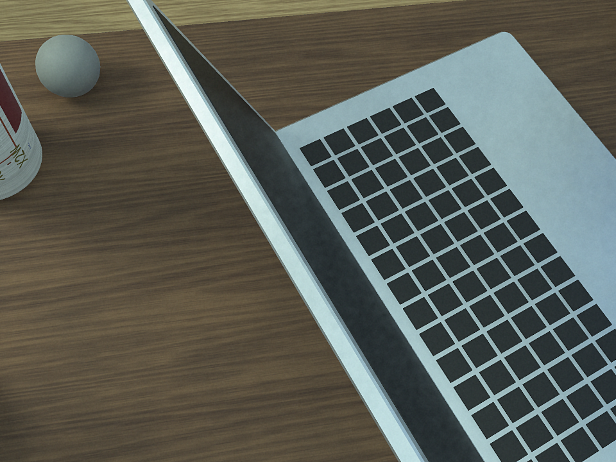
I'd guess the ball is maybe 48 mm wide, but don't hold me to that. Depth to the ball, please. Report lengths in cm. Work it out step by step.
True size ≈ 4.2 cm
Edges: (35, 66), (99, 66)
Size in pixels = 99 - 35 = 64 px
Focal length ≈ 760 px
Distance = focal length · true size / size in pixels = 760 · 4.2 / 64 = 49.9 cm
